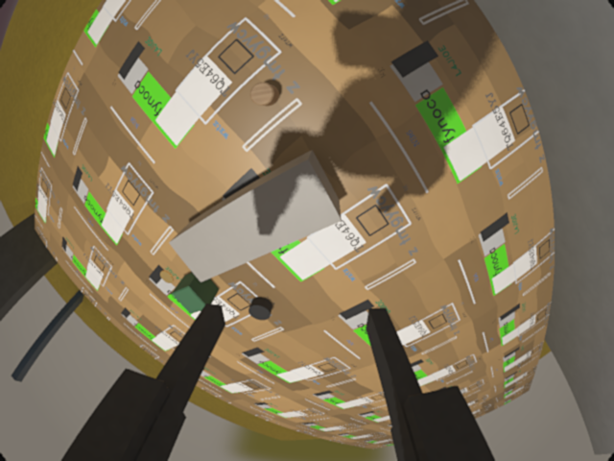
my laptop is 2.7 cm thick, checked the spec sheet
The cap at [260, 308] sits 28 cm from the camera.
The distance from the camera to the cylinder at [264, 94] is 16 cm.
